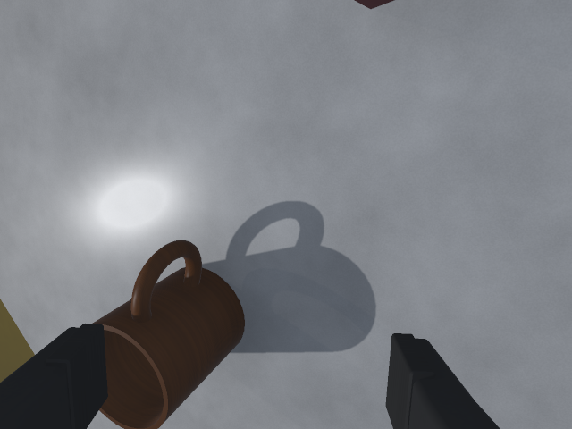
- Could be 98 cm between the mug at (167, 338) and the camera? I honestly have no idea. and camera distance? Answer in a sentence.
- The camera is 22.6 cm from the mug at (167, 338).
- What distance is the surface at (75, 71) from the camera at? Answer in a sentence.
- I'd estimate 28.4 cm.
